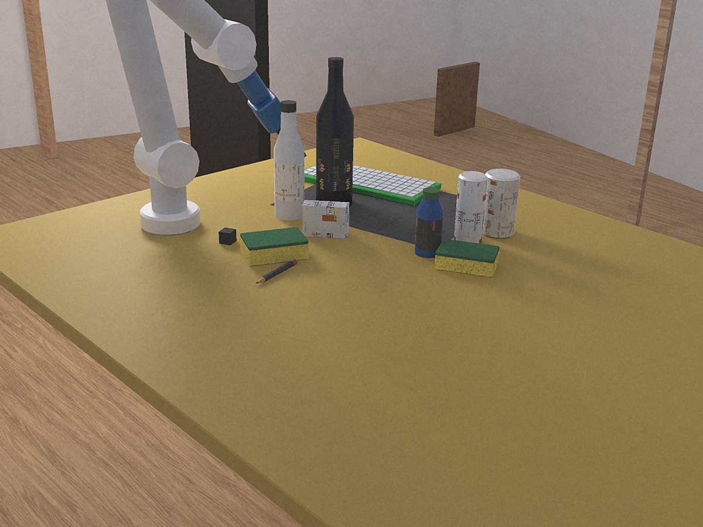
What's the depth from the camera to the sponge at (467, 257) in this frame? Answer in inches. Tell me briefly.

Looks like 60 in.

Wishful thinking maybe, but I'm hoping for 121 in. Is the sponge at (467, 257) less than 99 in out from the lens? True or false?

true

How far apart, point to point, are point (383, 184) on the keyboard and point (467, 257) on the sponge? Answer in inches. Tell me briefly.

About 17 in, straight-line.

